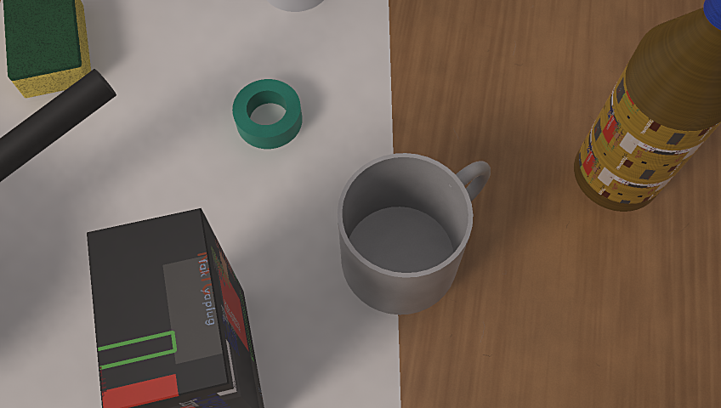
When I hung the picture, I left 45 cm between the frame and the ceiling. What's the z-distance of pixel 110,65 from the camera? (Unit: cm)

approximately 62 cm

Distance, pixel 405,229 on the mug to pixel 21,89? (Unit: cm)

approximately 33 cm

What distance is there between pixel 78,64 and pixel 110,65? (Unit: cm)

approximately 4 cm

